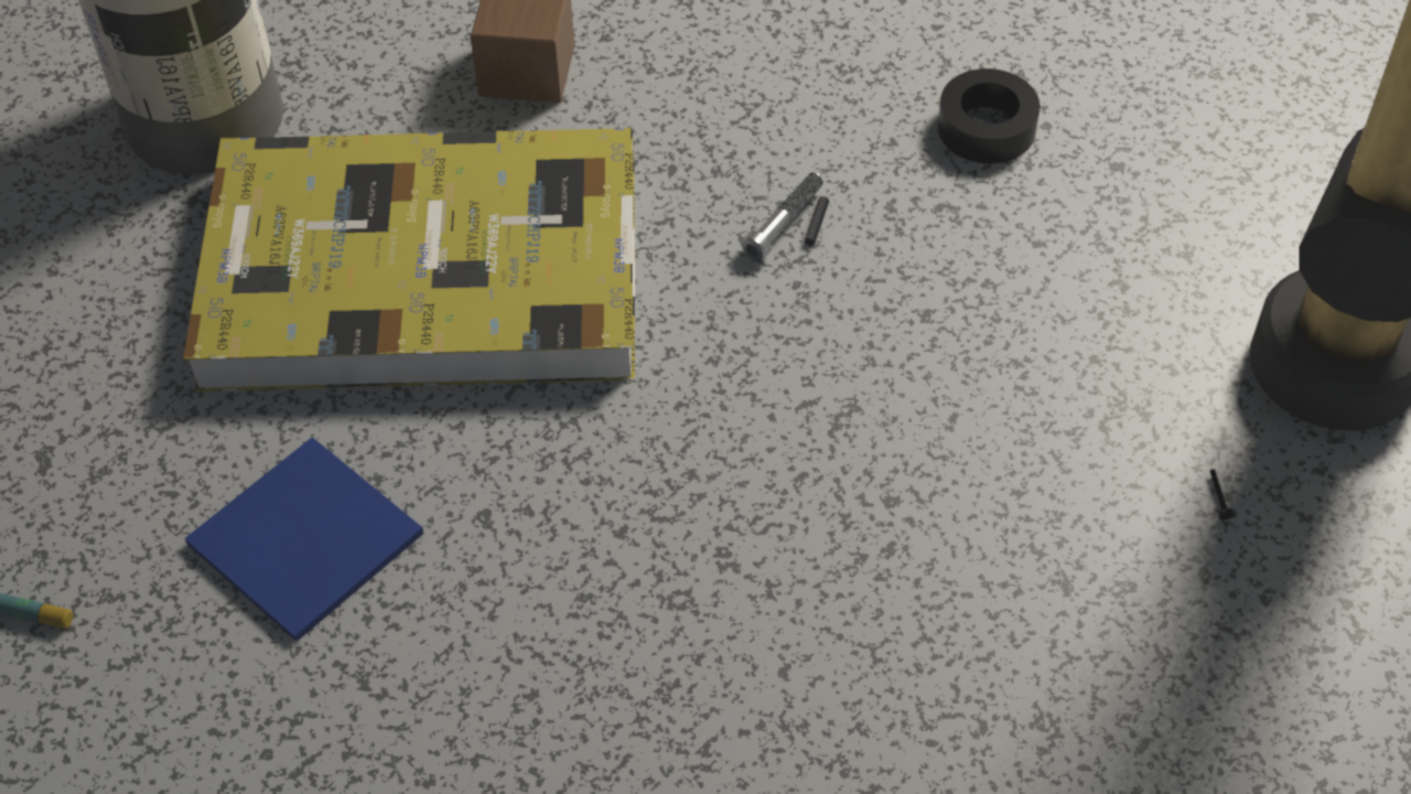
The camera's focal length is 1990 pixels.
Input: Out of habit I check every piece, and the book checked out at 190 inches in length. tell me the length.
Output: It looks closer to 9 inches, so I'd double-check that 190 inches.
